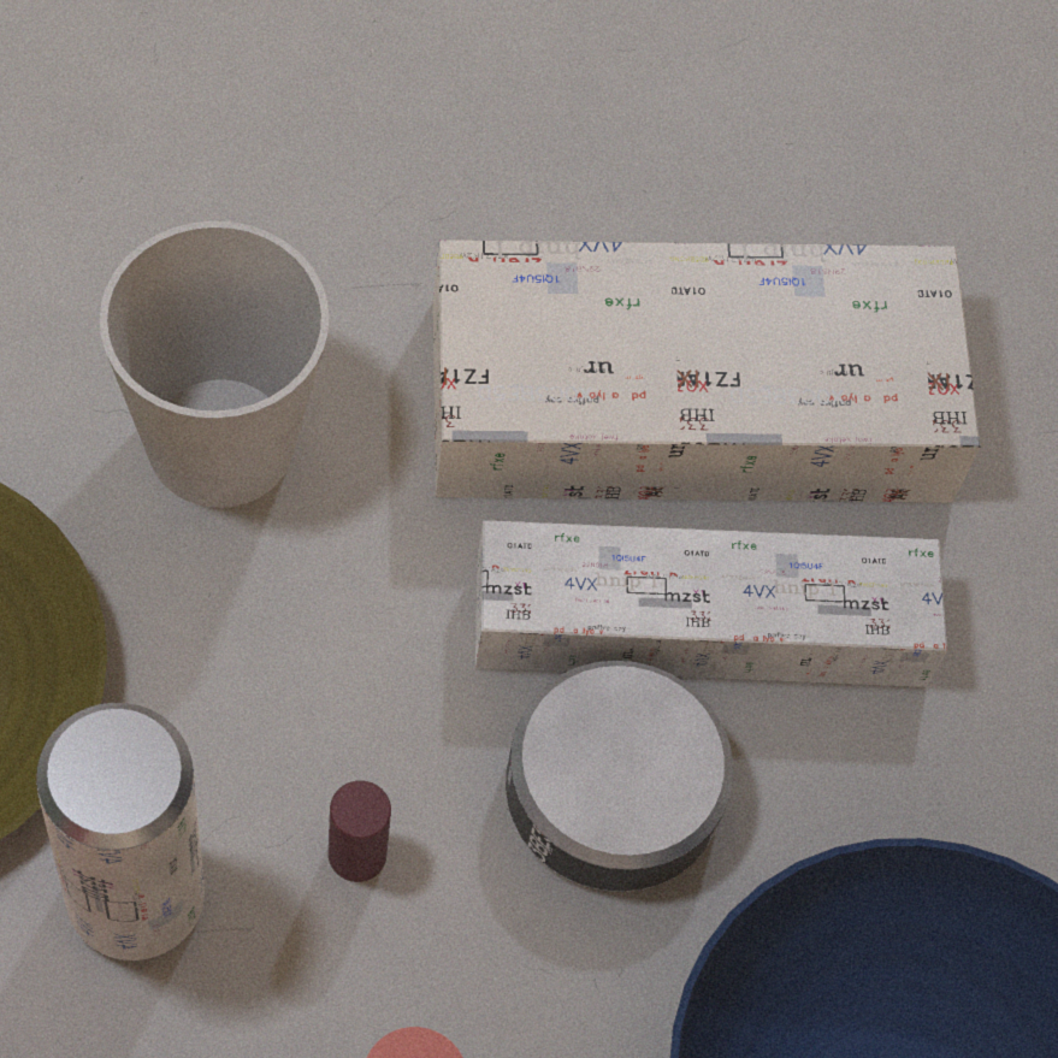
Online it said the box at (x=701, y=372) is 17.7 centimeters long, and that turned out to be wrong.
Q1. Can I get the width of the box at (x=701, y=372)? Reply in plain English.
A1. The span of the box at (x=701, y=372) from edge to edge is 10.5 centimeters.

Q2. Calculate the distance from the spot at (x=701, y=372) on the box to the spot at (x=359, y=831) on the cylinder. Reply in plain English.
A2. Going straight from the spot at (x=701, y=372) on the box to the spot at (x=359, y=831) on the cylinder covers 24 centimeters.

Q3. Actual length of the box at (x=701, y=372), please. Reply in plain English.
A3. The longest visible dimension of the box at (x=701, y=372) is 21.7 centimeters.

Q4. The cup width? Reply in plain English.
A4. The true width of the cup is 8.4 centimeters.

